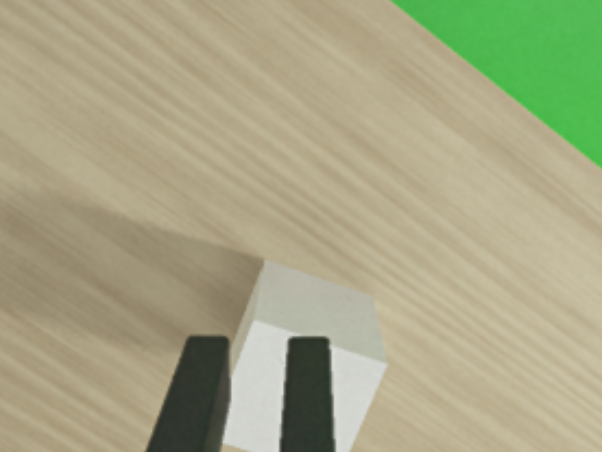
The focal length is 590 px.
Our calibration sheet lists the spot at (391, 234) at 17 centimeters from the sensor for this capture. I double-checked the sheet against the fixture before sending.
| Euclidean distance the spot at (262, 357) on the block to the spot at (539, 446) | 10 centimeters. |
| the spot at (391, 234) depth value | 17 centimeters. |
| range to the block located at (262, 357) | 15 centimeters. |
